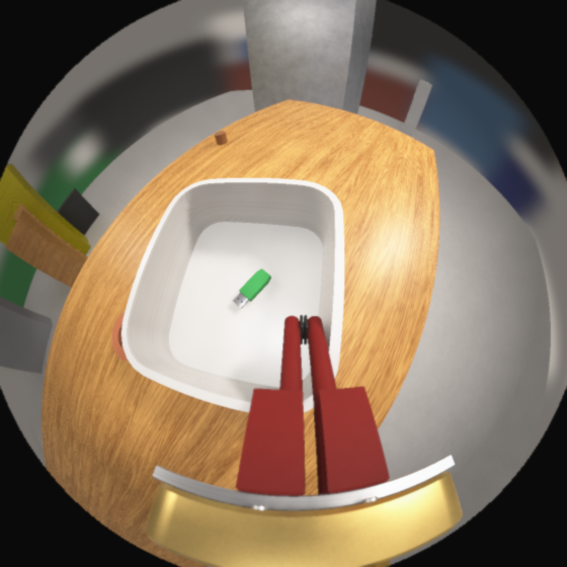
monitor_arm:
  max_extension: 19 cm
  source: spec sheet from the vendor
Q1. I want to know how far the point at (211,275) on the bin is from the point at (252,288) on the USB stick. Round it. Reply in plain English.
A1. The distance is about 6 cm.

